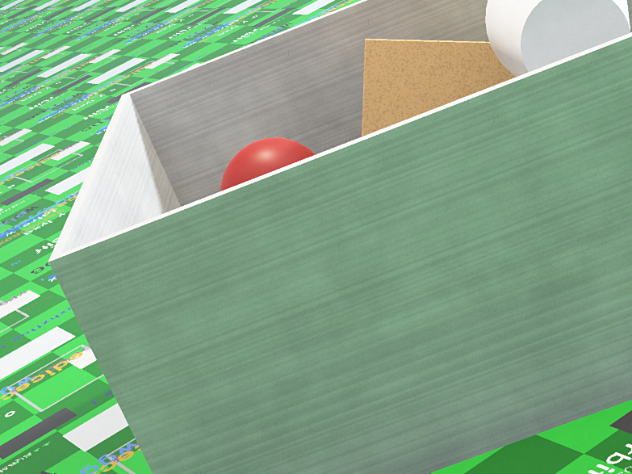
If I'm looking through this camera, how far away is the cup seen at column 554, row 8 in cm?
approximately 80.8 cm
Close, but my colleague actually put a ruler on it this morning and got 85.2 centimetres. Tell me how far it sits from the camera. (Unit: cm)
85.2 cm
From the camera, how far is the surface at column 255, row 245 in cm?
approximately 83.1 cm
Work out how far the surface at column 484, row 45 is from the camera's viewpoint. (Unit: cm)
approximately 96.6 cm
